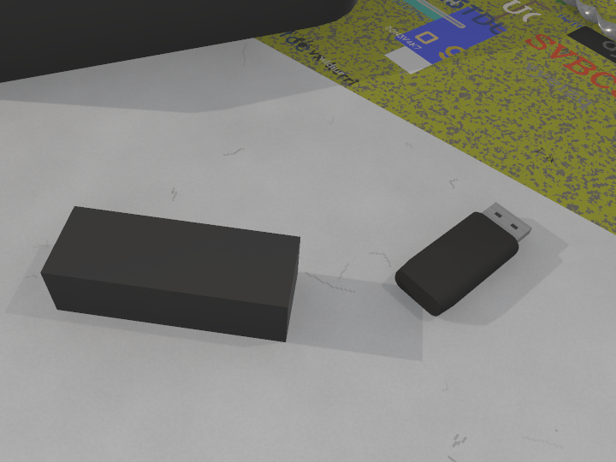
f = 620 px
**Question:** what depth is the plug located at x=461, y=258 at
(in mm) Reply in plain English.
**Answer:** The plug located at x=461, y=258 has a depth from the camera of 179 mm.

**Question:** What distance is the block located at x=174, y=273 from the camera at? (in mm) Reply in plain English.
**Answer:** The depth of the block located at x=174, y=273 is 159 mm.

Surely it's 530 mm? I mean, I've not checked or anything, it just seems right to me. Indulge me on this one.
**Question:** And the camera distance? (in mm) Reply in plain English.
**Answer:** In camera coordinates, the block located at x=174, y=273 has a depth of 159 mm.

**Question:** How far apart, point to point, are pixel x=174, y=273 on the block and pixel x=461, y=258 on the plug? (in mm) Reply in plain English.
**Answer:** As the crow flies, pixel x=174, y=273 on the block to pixel x=461, y=258 on the plug is 81 mm.

